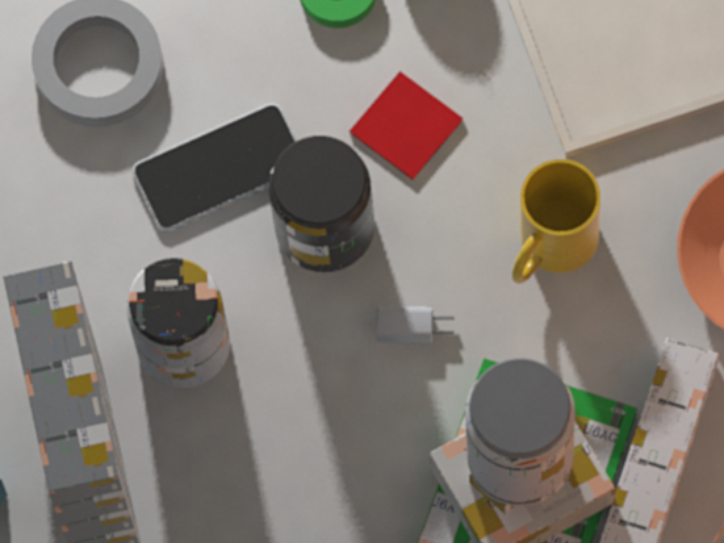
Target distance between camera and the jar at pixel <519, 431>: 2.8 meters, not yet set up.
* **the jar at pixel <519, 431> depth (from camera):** 3.9 meters
